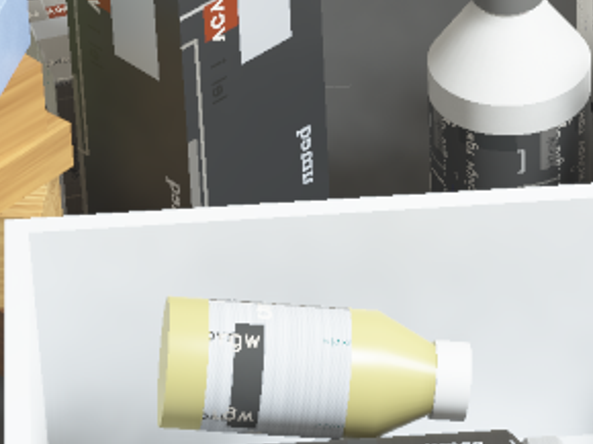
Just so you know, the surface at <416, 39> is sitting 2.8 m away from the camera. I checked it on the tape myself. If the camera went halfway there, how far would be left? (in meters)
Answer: 1.4
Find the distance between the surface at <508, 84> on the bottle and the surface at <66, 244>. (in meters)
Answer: 0.26
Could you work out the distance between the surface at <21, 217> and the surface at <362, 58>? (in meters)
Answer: 0.35
